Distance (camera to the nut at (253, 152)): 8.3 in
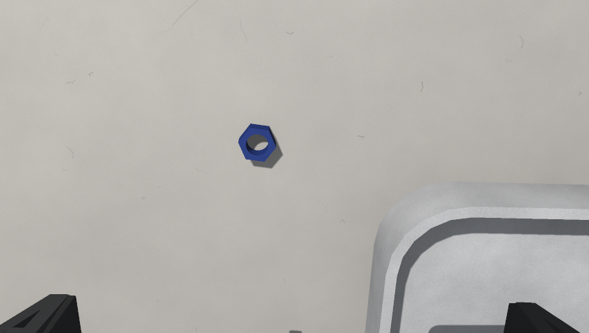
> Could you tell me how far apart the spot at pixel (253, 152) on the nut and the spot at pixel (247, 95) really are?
1 in
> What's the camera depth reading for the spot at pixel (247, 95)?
8.2 in
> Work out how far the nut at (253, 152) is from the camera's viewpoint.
8.3 in
